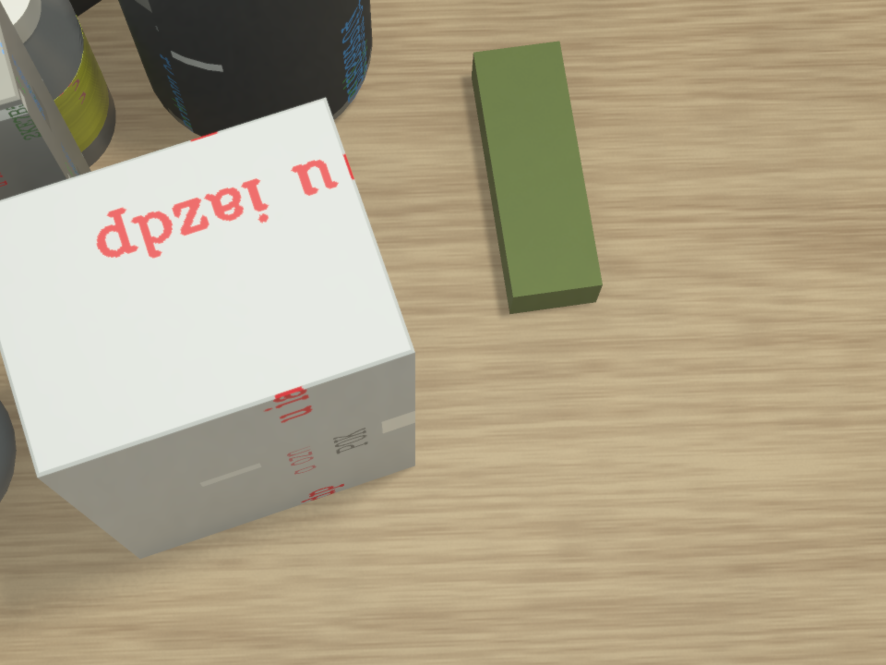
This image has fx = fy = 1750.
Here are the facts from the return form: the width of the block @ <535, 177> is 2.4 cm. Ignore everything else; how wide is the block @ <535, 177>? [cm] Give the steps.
Actual size = 2.4 cm (from the question)
There's nothing to calculate: the width is 2.4 cm.
